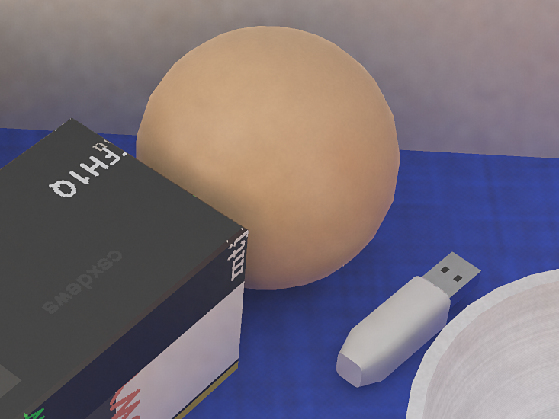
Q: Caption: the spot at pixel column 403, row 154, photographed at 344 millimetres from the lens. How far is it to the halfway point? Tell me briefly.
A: It works out to 172 millimetres.
